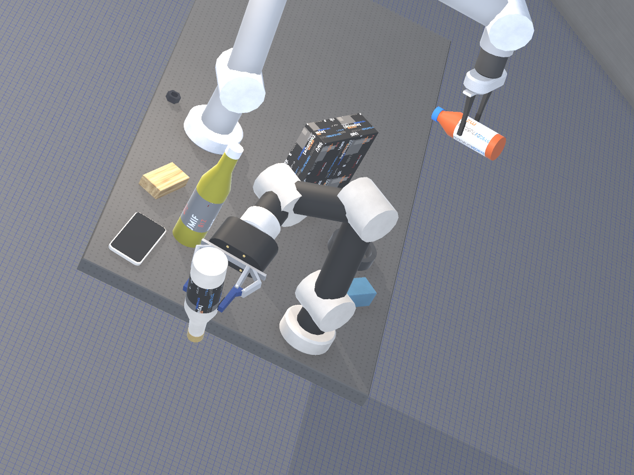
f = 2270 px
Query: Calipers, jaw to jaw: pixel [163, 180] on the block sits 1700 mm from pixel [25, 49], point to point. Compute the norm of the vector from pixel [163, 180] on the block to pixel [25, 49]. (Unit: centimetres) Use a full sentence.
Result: As the crow flies, pixel [163, 180] on the block to pixel [25, 49] is 170 cm.
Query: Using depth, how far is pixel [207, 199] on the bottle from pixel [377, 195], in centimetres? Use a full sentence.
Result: From pixel [207, 199] on the bottle to pixel [377, 195] it is 39 cm.
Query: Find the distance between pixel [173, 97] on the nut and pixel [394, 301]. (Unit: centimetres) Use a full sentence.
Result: As the crow flies, pixel [173, 97] on the nut to pixel [394, 301] is 139 cm.
